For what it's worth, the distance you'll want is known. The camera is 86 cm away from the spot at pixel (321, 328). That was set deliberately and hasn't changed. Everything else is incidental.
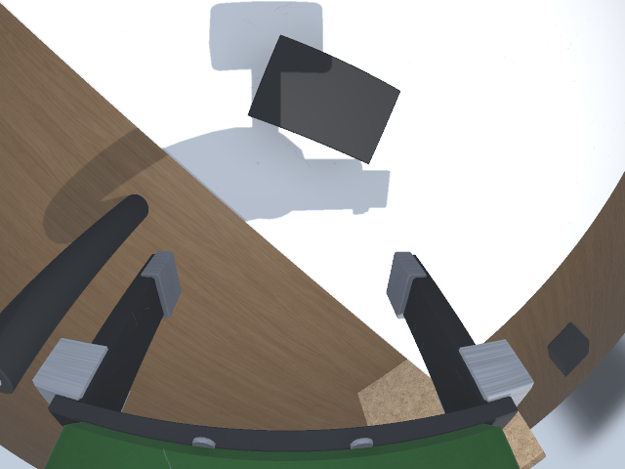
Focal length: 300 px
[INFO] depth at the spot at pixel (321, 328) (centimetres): 86
